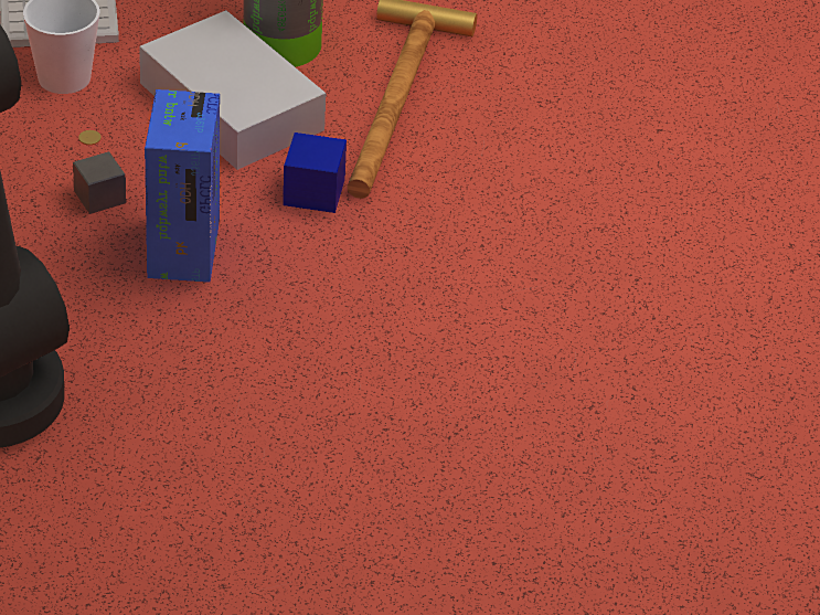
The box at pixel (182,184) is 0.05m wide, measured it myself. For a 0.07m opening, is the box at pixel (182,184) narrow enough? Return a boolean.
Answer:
true
